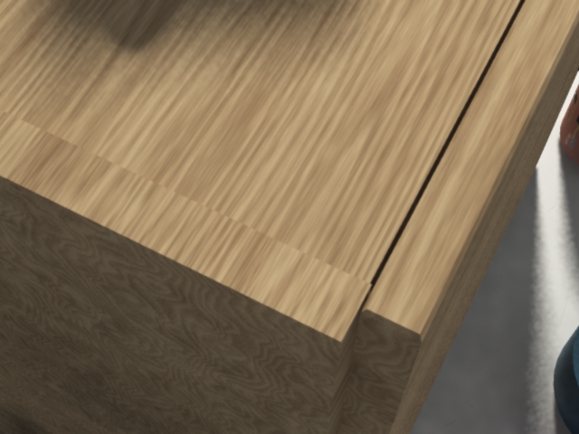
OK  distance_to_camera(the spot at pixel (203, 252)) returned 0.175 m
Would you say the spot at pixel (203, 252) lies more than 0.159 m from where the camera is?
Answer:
yes
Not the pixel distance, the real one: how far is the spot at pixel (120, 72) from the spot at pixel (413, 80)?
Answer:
0.058 m
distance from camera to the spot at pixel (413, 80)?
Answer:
0.194 m
